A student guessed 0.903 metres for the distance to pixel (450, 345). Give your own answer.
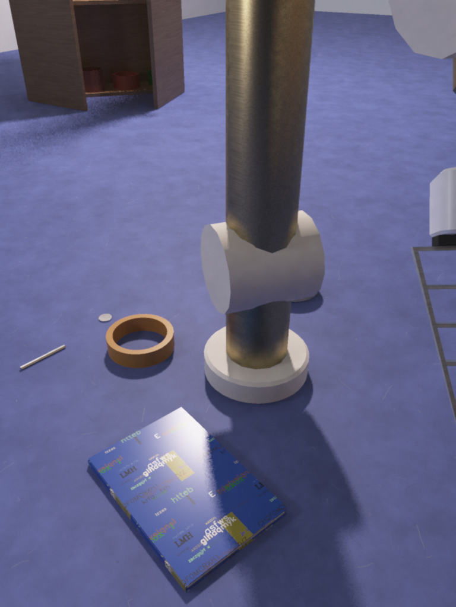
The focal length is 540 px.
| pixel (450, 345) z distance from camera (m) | 0.772 |
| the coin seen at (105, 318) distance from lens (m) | 0.823 |
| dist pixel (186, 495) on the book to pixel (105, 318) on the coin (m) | 0.354 |
